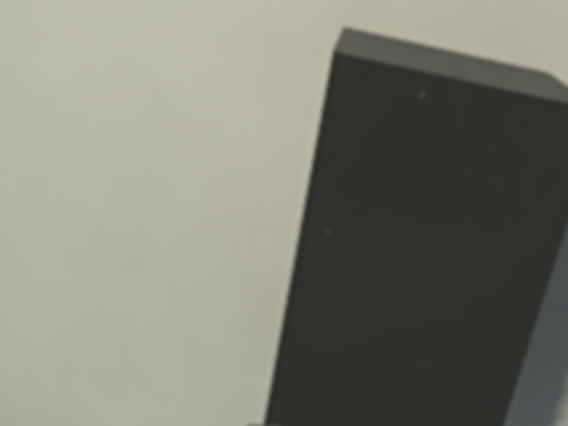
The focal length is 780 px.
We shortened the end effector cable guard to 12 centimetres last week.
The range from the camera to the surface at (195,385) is 40 centimetres.
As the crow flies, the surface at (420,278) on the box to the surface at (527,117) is 7 centimetres.
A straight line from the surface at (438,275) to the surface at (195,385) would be 18 centimetres long.
